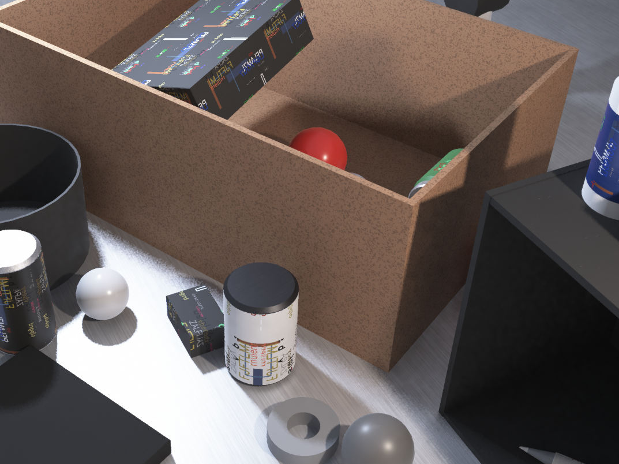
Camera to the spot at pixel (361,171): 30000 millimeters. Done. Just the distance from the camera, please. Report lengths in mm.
That 30000 millimeters doesn't fit this picture. I'd estimate 1186 millimeters.

